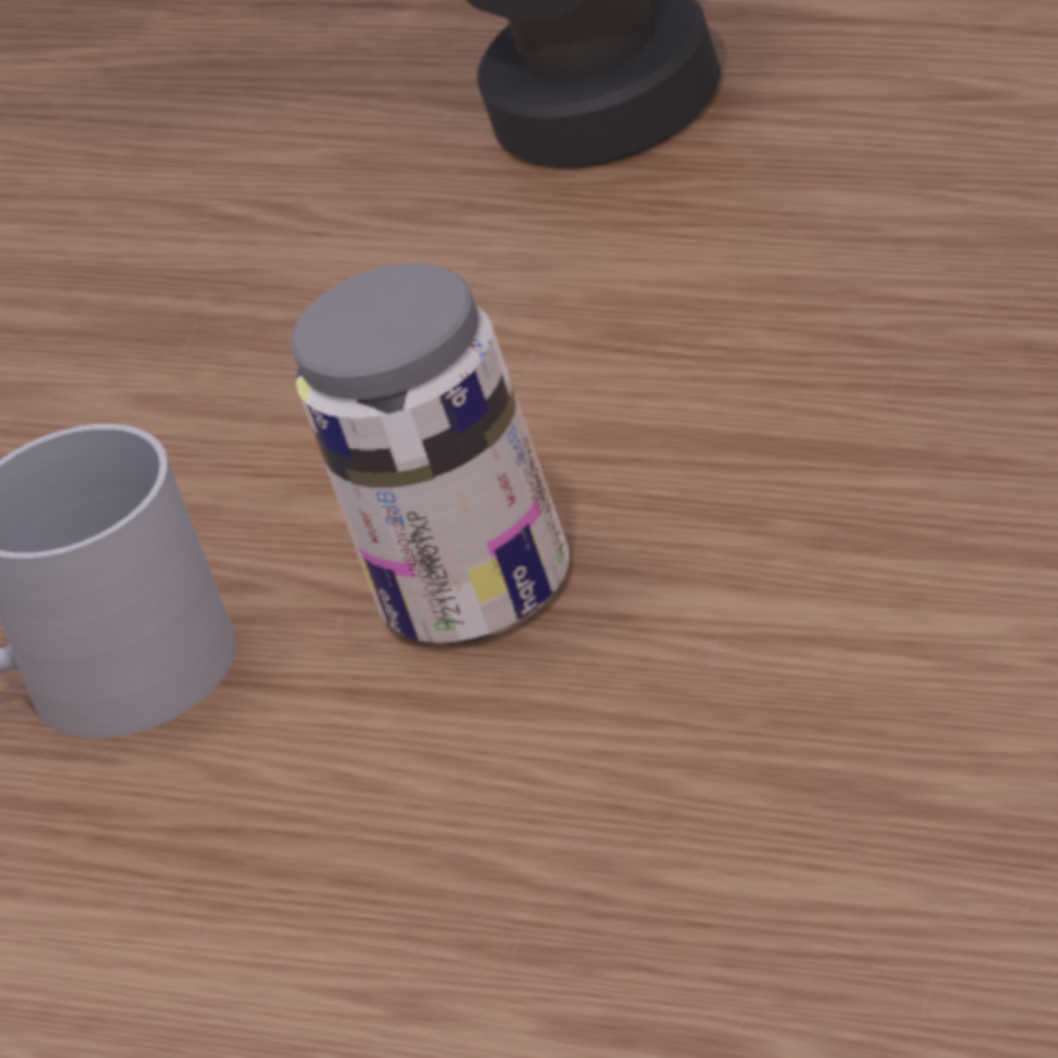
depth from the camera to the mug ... 2.68 m.
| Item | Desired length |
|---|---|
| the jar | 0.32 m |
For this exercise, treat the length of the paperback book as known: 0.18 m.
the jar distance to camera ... 2.65 m.
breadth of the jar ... 0.08 m.
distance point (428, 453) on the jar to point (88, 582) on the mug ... 0.15 m.
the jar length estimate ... 0.16 m.
